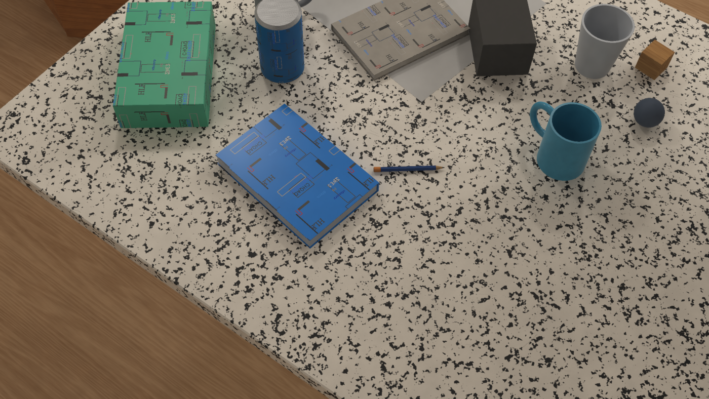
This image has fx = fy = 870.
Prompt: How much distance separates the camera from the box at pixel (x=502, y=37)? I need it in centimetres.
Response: 125.3 centimetres.

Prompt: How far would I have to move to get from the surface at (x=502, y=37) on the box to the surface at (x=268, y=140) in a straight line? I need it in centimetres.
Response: 36.9 centimetres.

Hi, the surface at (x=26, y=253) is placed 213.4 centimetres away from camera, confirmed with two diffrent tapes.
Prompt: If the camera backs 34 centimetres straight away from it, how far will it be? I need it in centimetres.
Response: 247.4 centimetres.

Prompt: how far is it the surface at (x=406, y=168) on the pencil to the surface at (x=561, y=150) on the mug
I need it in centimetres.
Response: 21 centimetres.

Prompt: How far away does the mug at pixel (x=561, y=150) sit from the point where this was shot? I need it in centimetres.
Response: 115.3 centimetres.

